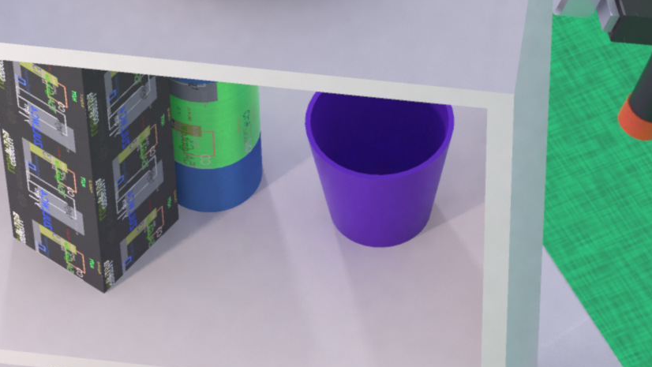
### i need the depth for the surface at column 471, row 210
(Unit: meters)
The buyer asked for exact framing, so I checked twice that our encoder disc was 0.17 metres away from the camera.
2.25 m.

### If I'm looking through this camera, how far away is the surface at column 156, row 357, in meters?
2.19 m.

